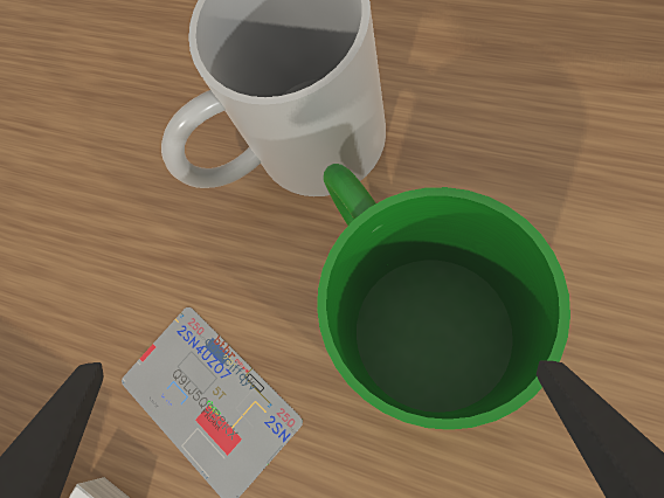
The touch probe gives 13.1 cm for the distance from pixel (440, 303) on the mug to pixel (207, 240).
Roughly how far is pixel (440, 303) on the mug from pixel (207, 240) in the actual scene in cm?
13.1 cm
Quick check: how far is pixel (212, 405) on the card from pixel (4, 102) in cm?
25.1 cm
